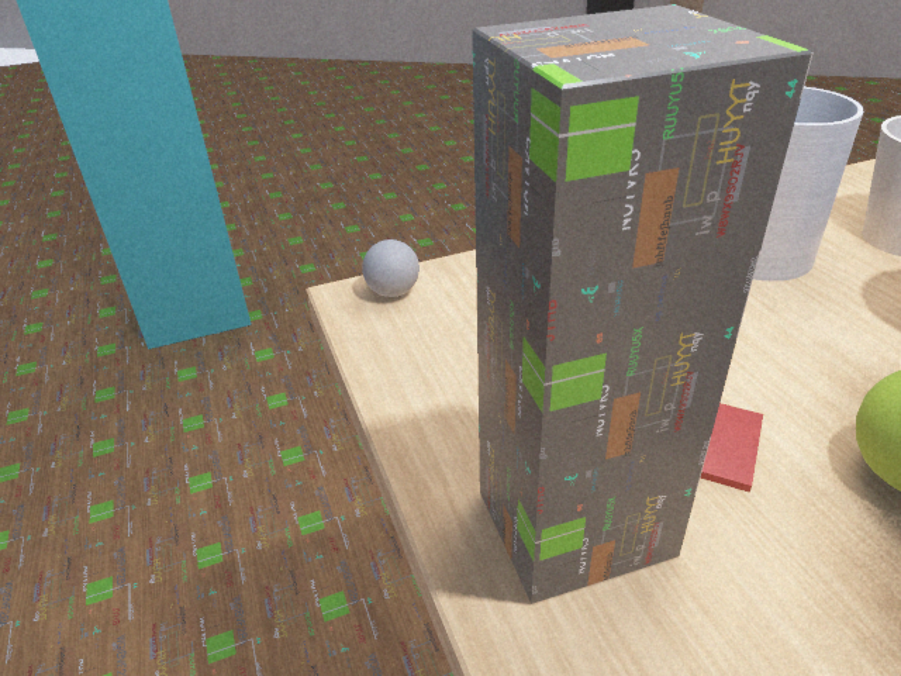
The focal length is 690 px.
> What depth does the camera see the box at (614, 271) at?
20.1 cm, roughly.
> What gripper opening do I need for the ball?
3.8 cm wide.
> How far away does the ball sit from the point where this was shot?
46.2 cm or so.
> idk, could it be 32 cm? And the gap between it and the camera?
That's 46.2 cm.
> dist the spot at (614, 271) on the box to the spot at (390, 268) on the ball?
About 27.7 cm apart.
